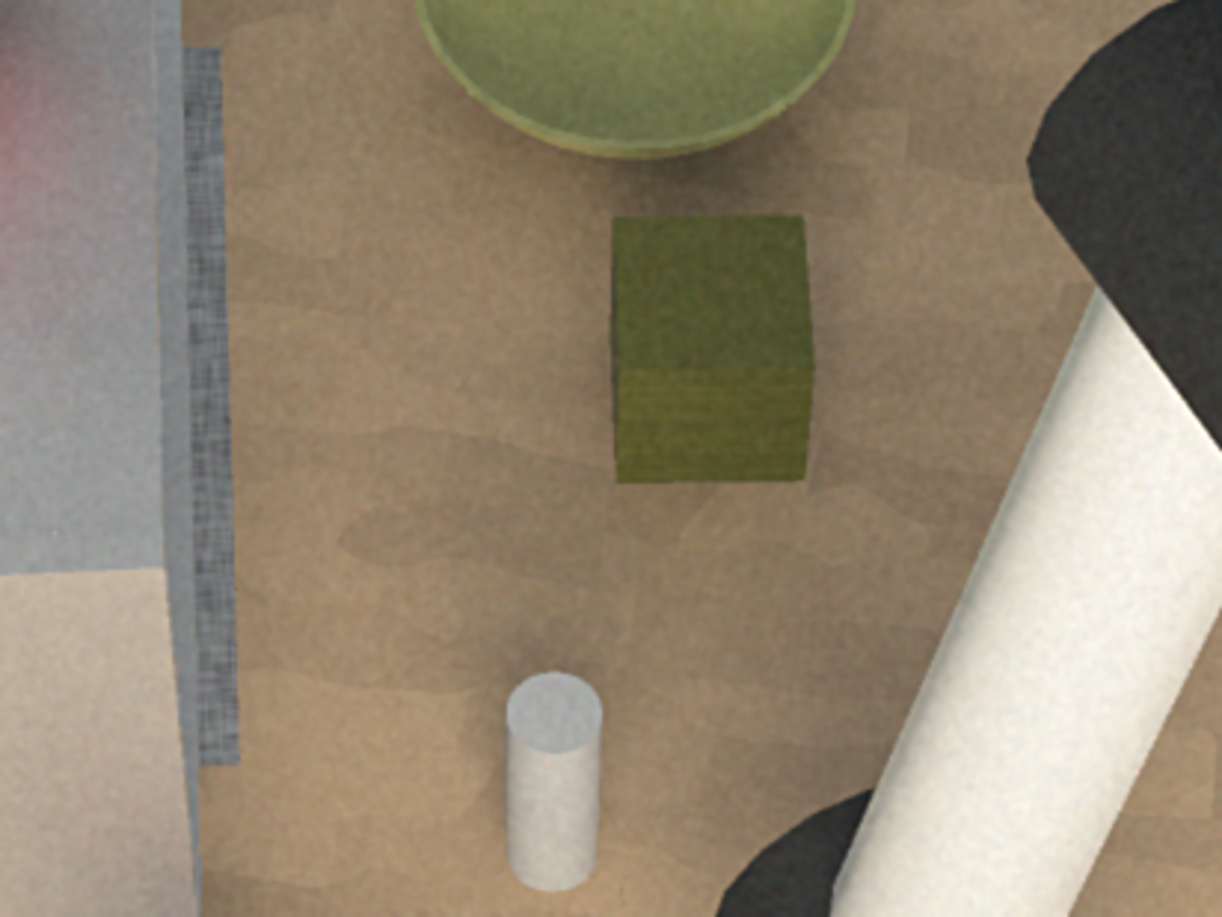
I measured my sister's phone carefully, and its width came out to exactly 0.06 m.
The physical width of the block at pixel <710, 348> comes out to 0.06 m.
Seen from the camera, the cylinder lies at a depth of 1.32 m.
